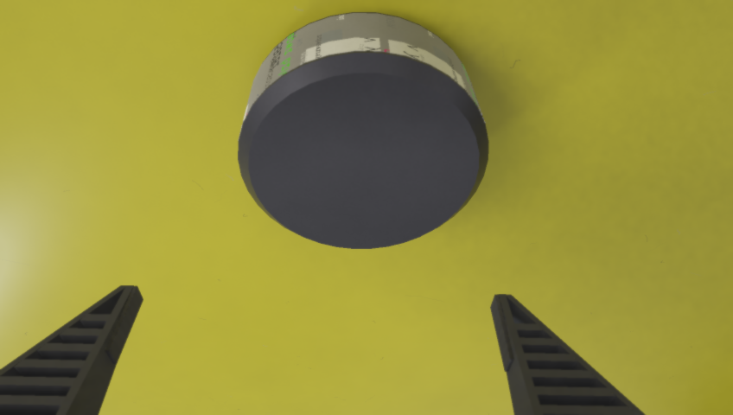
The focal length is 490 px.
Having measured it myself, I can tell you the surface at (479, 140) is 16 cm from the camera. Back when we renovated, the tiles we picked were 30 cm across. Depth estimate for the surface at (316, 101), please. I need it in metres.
0.147 meters
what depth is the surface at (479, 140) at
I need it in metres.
0.16 meters
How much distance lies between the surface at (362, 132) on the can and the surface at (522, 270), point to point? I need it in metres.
0.155 meters
